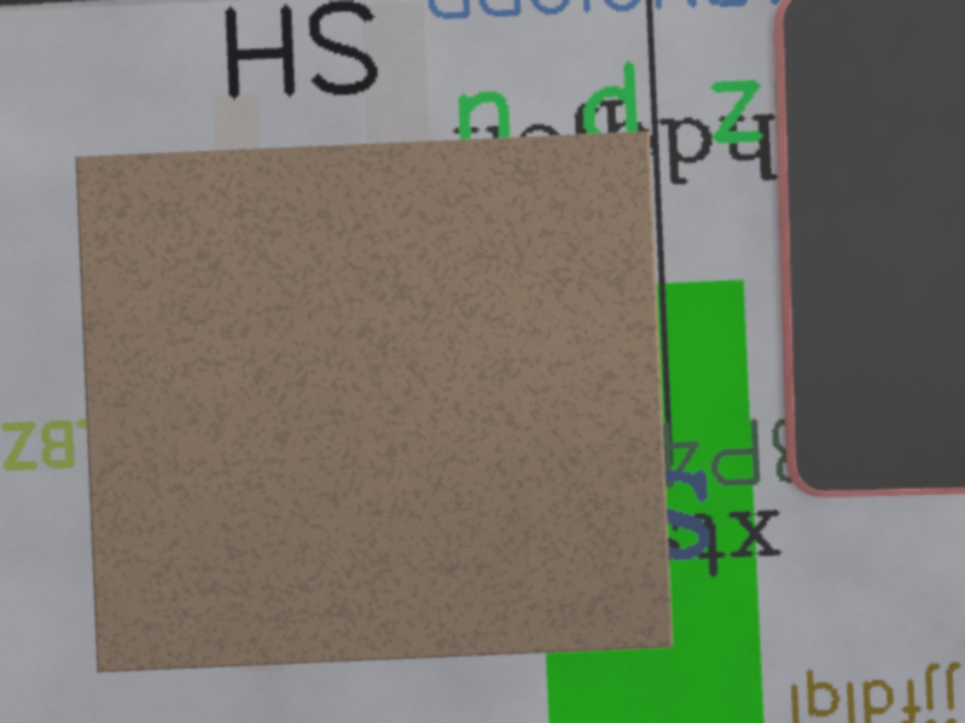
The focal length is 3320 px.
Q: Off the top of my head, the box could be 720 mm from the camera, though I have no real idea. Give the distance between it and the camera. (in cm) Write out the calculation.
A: True size ≈ 16.5 cm
Opposite edges: (86, 414), (659, 389)
Size in the image = sqrt((659 - 86)^2 + (414 - 389)^2) = 574 px
Depth = focal length * true size / size in the image = 3320 * 16.5 / 574 = 95.4 cm
